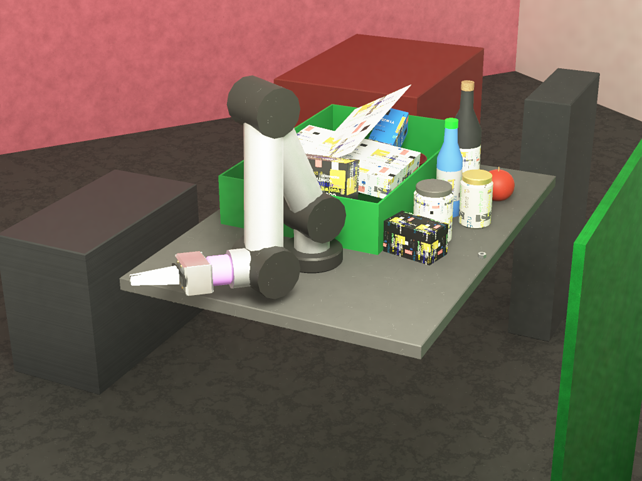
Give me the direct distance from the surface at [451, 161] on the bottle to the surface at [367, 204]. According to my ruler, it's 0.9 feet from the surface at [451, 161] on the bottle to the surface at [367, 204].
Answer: 0.9 feet
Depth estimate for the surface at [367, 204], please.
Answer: about 7.6 feet
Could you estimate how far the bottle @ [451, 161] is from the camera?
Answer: about 8.2 feet
